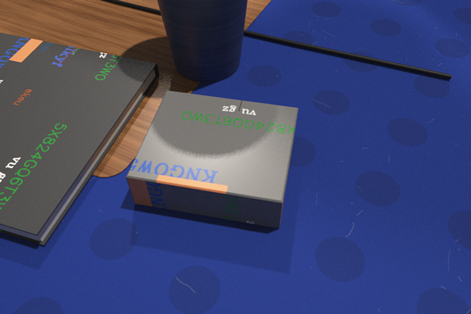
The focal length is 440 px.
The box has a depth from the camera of 0.243 m.
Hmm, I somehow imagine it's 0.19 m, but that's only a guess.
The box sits 0.243 m from the camera.
